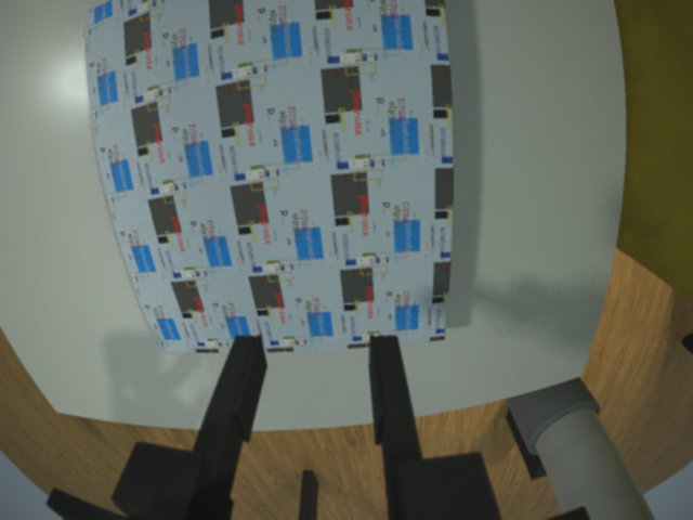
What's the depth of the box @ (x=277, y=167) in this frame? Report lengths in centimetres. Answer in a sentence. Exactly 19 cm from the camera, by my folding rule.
That's given as 19 cm.
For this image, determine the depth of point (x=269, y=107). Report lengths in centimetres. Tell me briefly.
17.5 cm from the camera.
